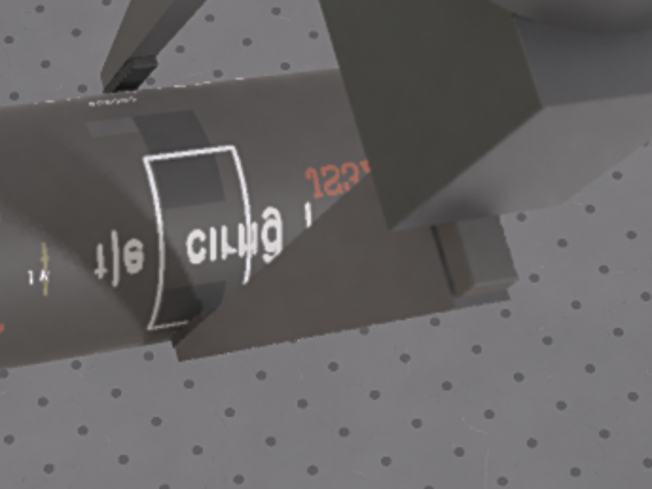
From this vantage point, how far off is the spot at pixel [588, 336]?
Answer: 165.5 cm.
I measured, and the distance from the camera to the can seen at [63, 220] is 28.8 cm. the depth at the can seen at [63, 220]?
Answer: 28.8 cm.
